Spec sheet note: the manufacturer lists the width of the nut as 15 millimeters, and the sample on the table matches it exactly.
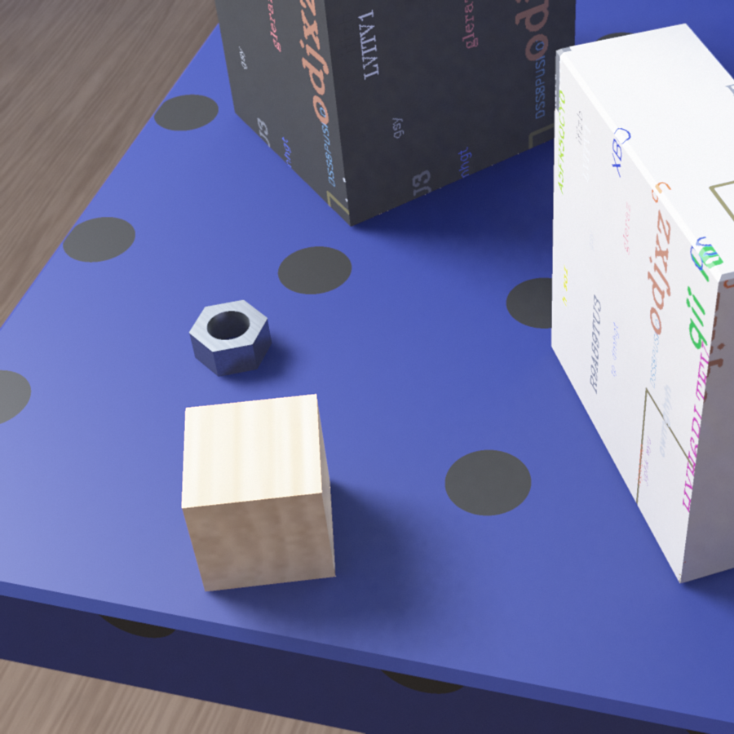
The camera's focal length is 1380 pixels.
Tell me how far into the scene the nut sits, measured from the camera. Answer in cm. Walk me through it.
Actual size ≈ 1.5 cm (from the question)
Edges: (193, 345), (269, 331)
Apparent size = √((269 − 193)² + (345 − 331)²) = 77 px
Distance from the camera = focal length × actual size ÷ apparent size = 1380 × 1.5 ÷ 77 = 26.9 cm
